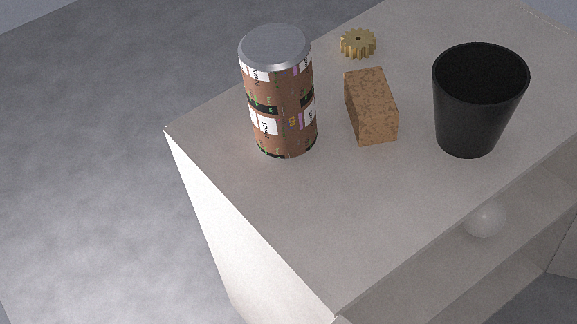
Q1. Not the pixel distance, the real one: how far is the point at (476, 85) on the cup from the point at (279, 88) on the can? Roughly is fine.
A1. 21 cm

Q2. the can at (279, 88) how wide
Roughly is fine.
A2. 6 cm

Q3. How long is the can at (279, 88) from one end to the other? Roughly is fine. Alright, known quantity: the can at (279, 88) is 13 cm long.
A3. 13 cm

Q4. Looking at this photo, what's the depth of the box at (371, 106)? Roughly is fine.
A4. 57 cm

